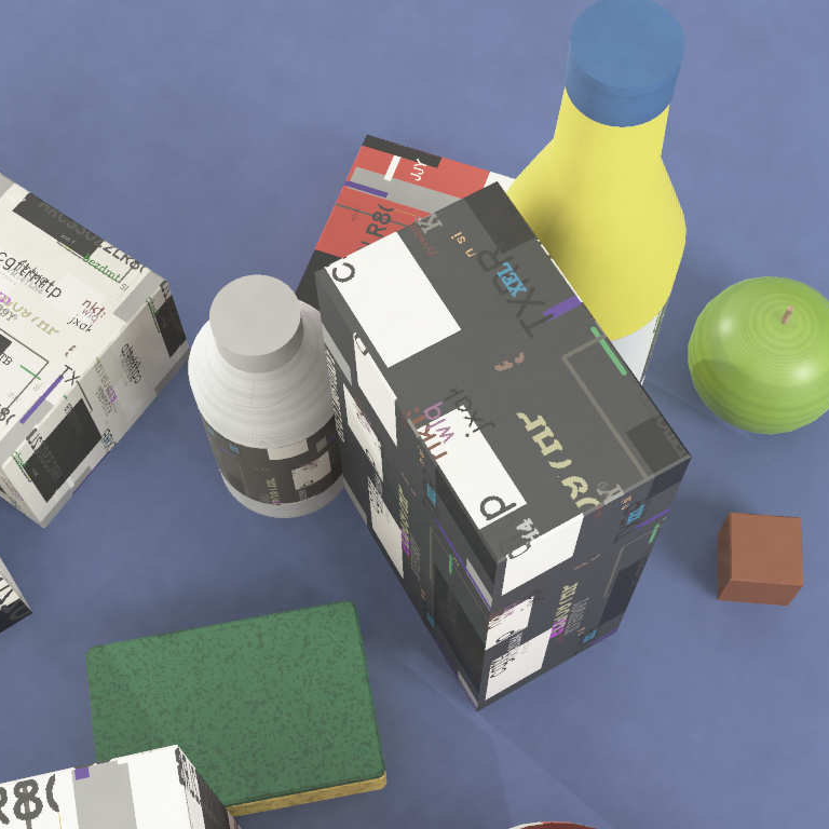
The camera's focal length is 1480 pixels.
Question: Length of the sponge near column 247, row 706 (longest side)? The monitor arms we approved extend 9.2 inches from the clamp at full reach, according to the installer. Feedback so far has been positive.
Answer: Maybe 3.9 inches.

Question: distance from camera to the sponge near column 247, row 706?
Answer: That's 20.5 inches.

